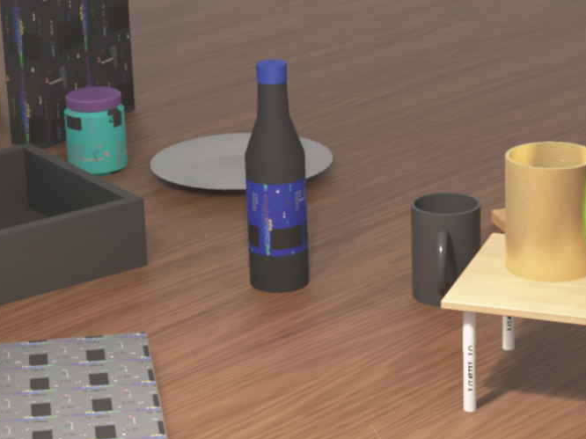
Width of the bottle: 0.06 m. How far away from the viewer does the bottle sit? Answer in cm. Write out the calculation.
True size = 6.0 cm, as given
Edges: (245, 177), (306, 175)
Size in the image = √((306 − 245)² + (177 − 175)²) = 61 px
Focal length ≈ 1790 px
Depth = focal length × true size ÷ size in the image = 1790 × 6.0 ÷ 61 = 176.1 cm
